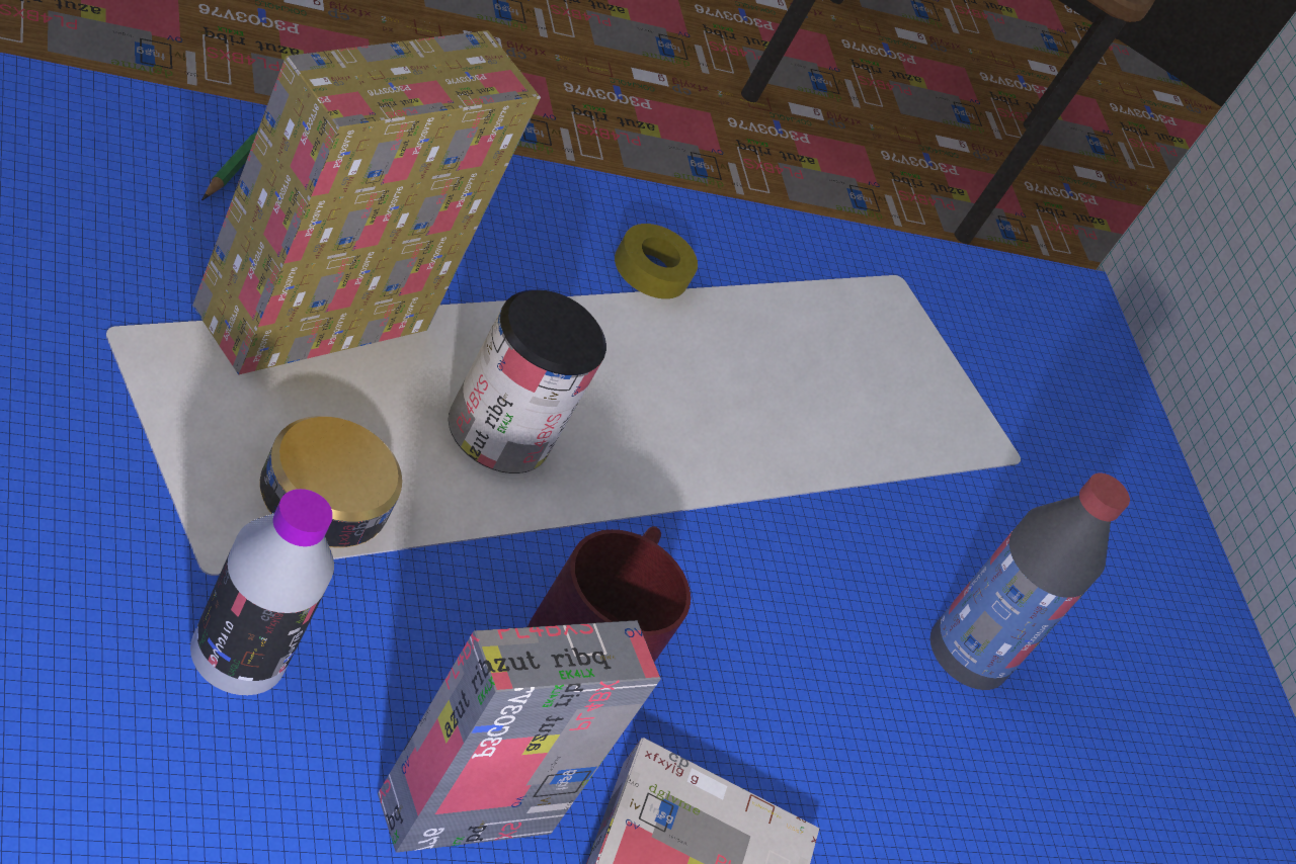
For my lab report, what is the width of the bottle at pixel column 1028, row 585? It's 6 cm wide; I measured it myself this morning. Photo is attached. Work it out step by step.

True span = 6.0 cm (from the question)
Answer: 6.0 cm
